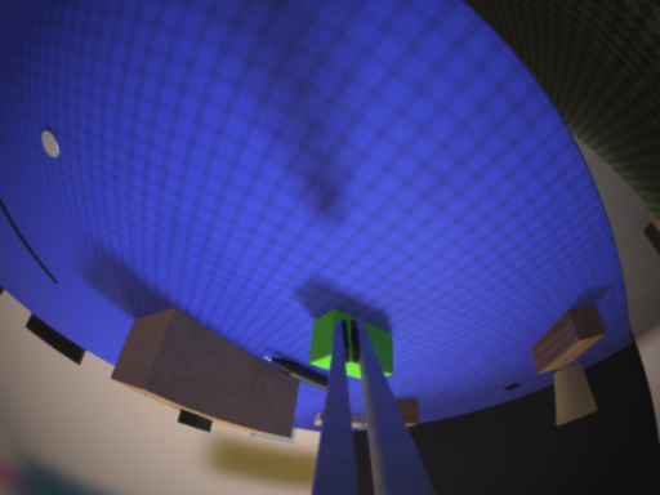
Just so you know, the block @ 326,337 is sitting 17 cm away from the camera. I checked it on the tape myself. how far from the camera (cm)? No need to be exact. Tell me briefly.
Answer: 17 cm, going by the figure you gave.
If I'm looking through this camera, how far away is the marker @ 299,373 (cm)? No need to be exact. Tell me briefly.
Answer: 27 cm.
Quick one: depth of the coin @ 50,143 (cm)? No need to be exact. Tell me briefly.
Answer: 9 cm.
